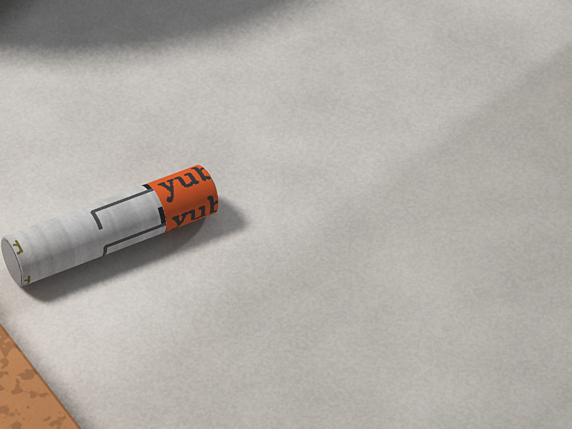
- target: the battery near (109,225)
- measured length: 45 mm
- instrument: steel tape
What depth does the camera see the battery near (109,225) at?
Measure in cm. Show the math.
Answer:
Real size ≈ 4.5 cm (your figure)
Endpoints: (5, 264), (215, 186)
Size in pixels = √((215 − 5)² + (264 − 186)²) = 224 px
Focal length ≈ 2020 px
Distance = focal length × real size ÷ size in pixels = 2020 × 4.5 ÷ 224 = 40.6 cm
